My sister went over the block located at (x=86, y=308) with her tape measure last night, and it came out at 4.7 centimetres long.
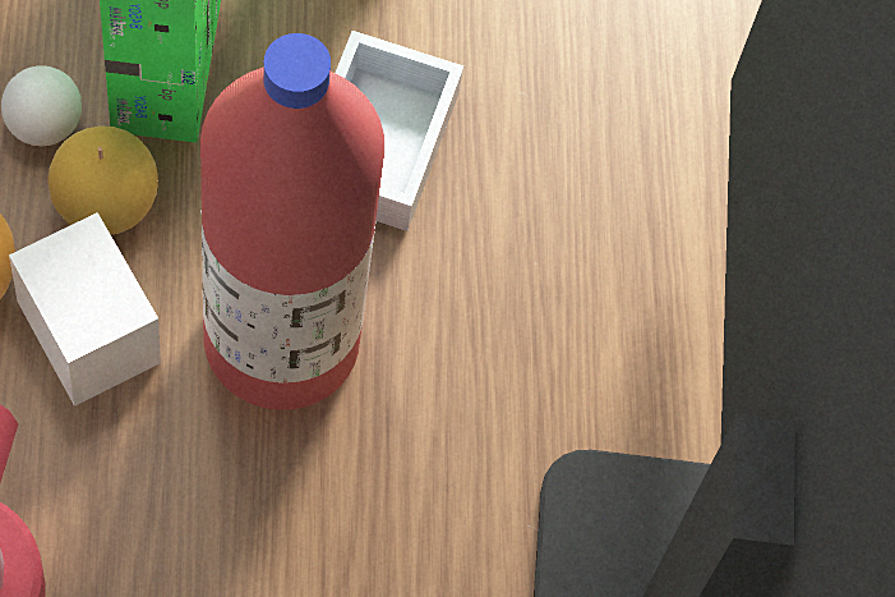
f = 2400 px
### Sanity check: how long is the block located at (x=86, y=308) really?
4.7 centimetres

